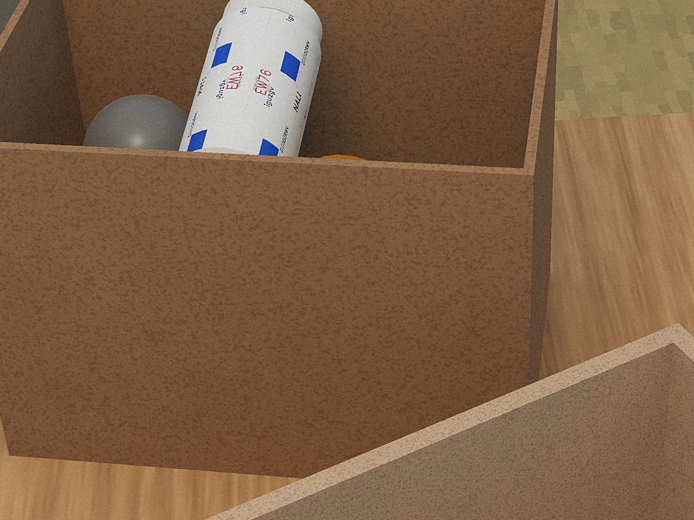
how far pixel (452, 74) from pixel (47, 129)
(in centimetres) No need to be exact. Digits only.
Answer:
24
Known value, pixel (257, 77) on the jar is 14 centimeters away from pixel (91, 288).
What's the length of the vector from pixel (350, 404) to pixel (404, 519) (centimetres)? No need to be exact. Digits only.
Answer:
17
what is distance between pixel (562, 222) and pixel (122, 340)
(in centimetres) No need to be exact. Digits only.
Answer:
35
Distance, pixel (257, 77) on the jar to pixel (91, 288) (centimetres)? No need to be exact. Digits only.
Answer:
14
